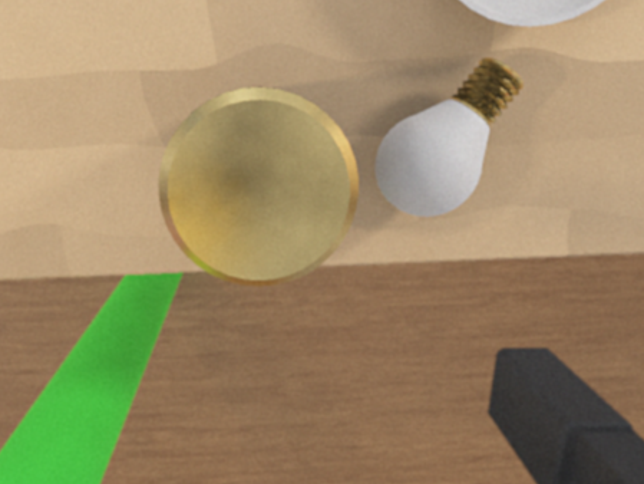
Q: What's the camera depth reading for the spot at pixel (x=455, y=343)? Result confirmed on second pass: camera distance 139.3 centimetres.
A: 139.3 centimetres.
